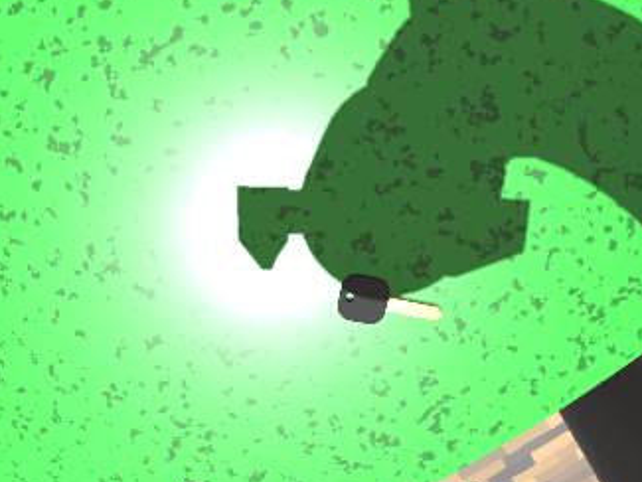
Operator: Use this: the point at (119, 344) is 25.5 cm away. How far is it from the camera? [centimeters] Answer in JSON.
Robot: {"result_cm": 25.5}
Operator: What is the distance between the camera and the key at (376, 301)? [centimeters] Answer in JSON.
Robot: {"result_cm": 24.4}
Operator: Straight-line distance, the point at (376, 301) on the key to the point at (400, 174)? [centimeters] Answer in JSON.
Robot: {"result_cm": 5.6}
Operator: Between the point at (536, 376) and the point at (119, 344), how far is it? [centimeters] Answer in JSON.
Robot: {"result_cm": 20.7}
